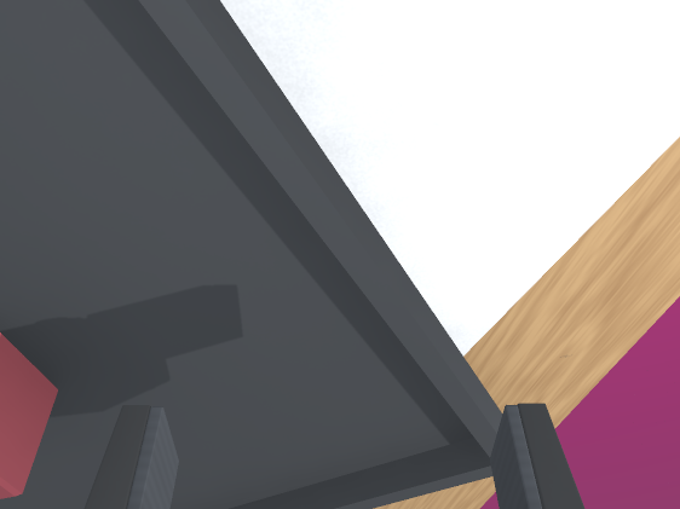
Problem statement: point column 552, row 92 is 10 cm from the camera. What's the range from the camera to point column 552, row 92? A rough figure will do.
Depth: 10 cm.
